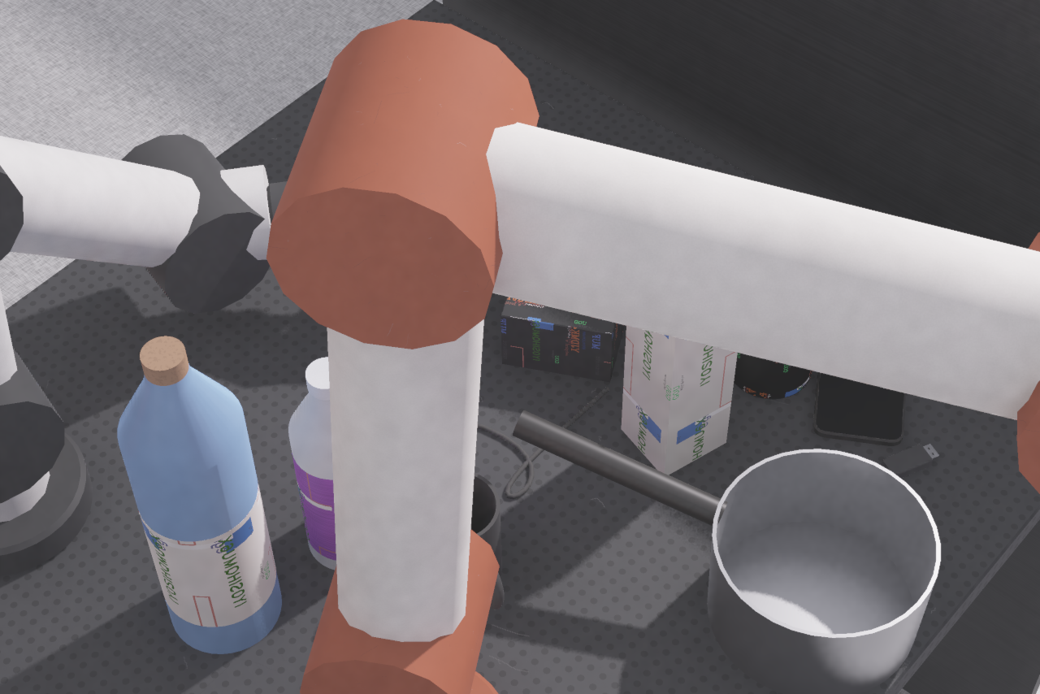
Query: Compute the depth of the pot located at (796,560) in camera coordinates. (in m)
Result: The camera is 1.44 m from the pot located at (796,560).
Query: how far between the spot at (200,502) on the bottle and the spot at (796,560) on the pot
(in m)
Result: Looks like 0.49 m.
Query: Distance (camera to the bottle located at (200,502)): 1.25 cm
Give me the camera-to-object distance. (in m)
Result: I think there's been a mix-up: it looks like 1.25 m, not 1.25 cm.
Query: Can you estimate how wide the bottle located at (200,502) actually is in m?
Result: 0.09 m
